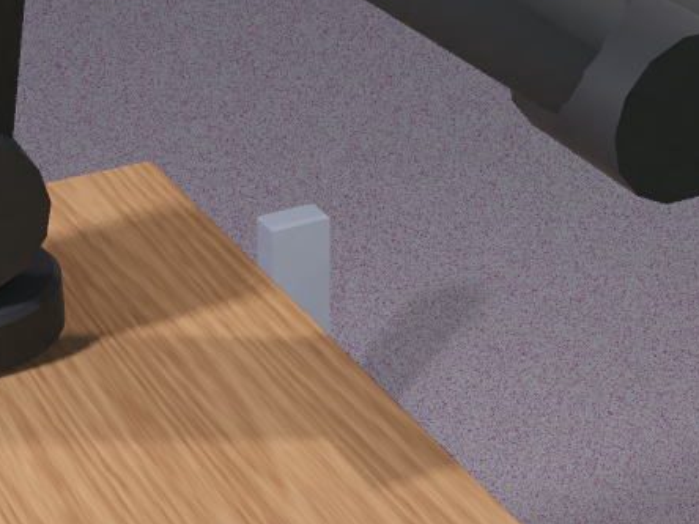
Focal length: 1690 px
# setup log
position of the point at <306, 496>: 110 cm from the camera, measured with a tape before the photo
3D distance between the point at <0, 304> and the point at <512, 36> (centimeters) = 42
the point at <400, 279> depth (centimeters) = 332
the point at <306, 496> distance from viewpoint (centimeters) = 110
